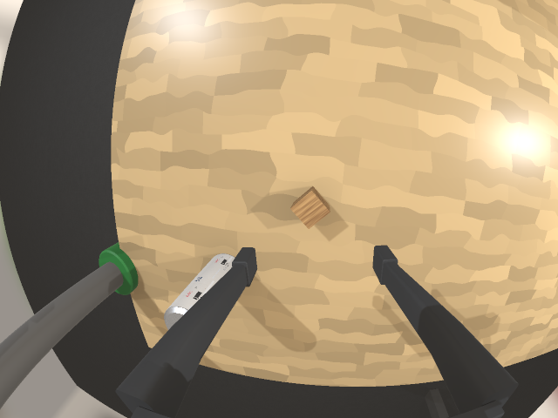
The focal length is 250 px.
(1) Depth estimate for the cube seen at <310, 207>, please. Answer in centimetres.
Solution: That's 26.6 cm.
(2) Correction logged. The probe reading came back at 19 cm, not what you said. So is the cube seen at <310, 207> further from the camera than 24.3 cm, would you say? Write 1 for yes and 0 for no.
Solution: 0
